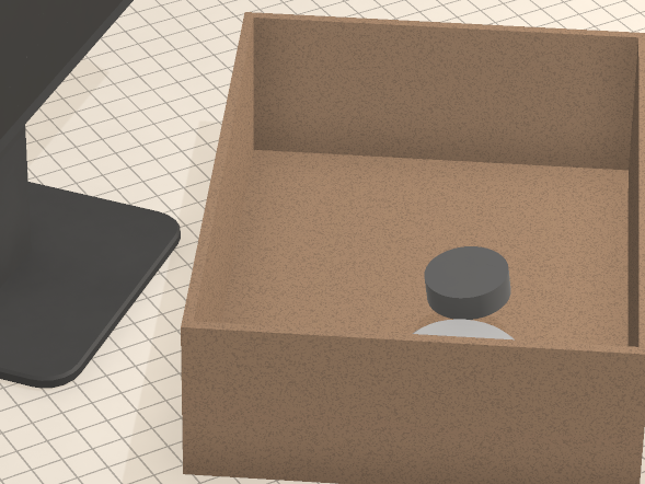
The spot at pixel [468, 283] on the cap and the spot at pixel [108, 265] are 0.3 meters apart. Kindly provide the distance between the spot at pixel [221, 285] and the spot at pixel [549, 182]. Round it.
Approximately 0.3 meters
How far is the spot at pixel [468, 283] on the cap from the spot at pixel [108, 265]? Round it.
0.3 meters
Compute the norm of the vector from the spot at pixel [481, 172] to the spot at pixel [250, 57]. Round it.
Approximately 0.2 meters
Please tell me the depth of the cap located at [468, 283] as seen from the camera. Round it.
Approximately 2.4 meters
